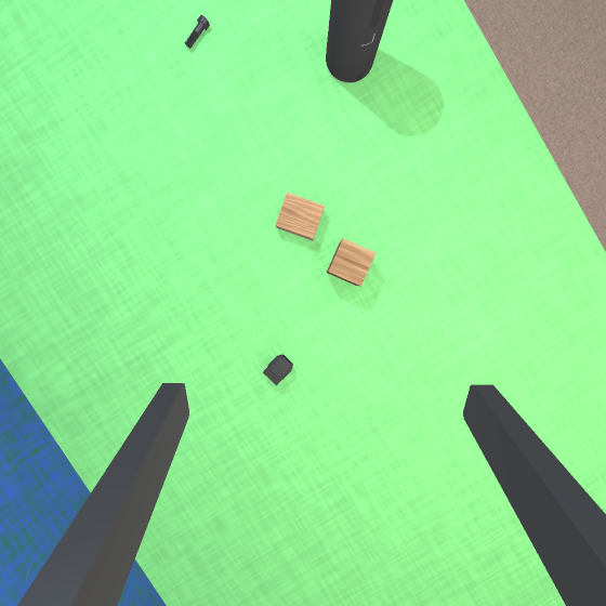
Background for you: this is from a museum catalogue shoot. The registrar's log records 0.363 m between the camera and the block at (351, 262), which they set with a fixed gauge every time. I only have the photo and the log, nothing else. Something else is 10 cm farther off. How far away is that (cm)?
46.3 cm
